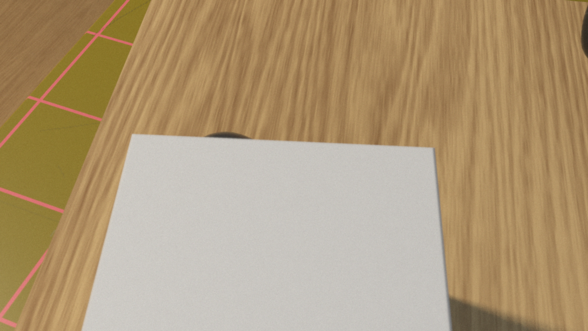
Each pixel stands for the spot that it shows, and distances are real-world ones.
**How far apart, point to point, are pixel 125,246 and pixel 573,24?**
Somewhere around 28.1 cm.

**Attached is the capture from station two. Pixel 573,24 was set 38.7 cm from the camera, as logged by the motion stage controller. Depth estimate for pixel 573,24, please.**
That's 38.7 cm.

